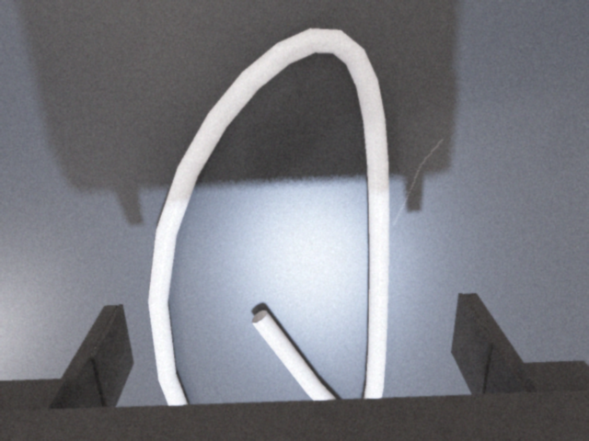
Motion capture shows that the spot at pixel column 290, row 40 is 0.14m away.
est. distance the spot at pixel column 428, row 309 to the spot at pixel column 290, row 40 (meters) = 0.107
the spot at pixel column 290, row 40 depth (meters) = 0.14
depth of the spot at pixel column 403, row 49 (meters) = 0.147
